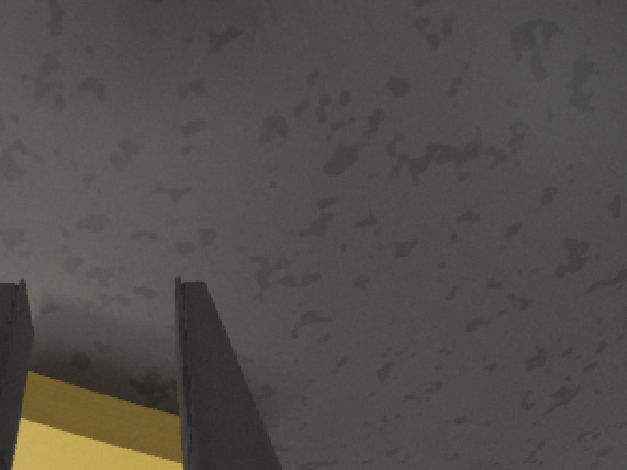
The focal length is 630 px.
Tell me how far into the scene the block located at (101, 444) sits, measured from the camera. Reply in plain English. The distance between the lens and the block located at (101, 444) is 20.8 cm.
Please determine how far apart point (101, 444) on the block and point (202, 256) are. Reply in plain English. The segment joining point (101, 444) on the block and point (202, 256) has a length of 8 cm.
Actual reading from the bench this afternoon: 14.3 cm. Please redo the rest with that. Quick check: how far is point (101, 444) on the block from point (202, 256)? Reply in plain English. Straight-line distance, point (101, 444) on the block to point (202, 256): 14.3 cm.
